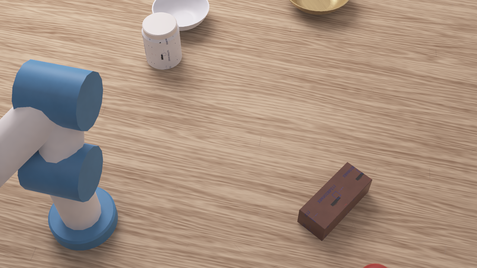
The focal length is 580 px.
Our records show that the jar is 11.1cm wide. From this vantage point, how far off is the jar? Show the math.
Actual span = 11.1 cm (given)
Opposite edges: (144, 43), (179, 37)
Span in pixels = √((179 - 144)² + (43 - 37)²) = 36 px
Distance from the camera = focal length × actual span / span in pixels = 580 × 11.1 / 36 = 178.8 cm
